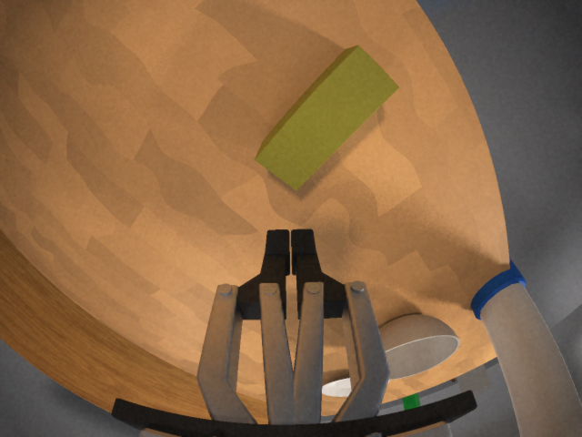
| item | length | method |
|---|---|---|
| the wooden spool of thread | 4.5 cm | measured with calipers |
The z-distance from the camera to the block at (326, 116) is 12.1 cm.
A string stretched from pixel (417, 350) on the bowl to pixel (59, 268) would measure 55.9 cm.
